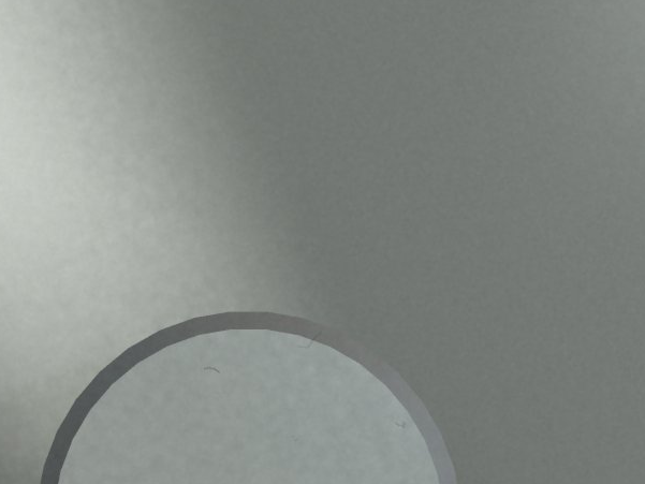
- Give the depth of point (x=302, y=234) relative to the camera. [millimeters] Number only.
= 352
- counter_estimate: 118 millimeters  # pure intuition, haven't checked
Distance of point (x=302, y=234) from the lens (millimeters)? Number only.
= 352
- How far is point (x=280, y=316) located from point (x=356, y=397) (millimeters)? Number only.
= 23
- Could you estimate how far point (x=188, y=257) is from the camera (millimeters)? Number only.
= 350
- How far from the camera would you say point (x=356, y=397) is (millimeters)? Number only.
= 312
